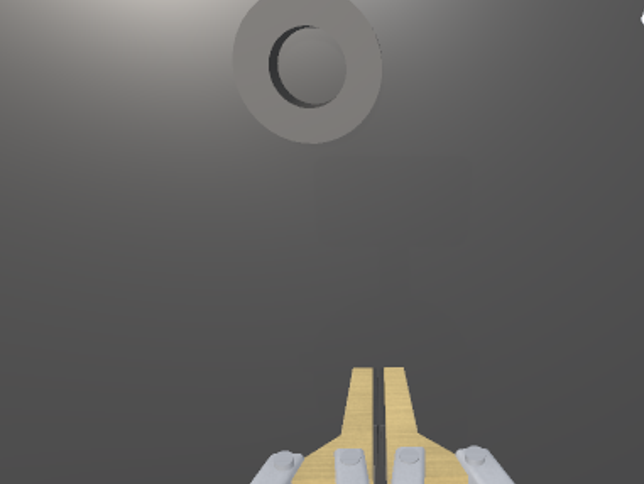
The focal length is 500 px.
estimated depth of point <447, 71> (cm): 22.2
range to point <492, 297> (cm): 25.8
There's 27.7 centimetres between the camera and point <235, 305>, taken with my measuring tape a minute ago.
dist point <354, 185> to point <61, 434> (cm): 23.4
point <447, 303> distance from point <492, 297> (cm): 2.4
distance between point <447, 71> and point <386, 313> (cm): 12.6
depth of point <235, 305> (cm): 27.7
